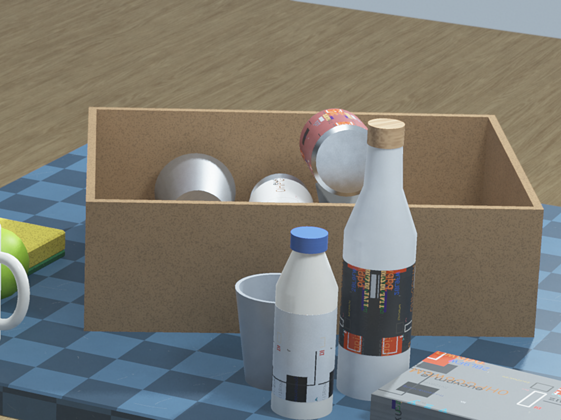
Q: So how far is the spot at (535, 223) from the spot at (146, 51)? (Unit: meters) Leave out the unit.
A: 4.37
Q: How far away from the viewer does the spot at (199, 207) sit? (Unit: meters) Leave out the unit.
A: 2.19
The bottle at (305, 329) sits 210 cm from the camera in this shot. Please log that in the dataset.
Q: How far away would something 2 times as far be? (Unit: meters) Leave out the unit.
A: 4.2
